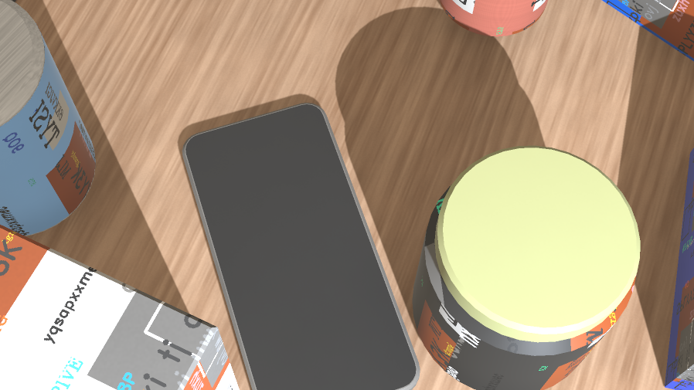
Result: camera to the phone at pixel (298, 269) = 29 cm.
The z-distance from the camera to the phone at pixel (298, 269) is 29 cm.
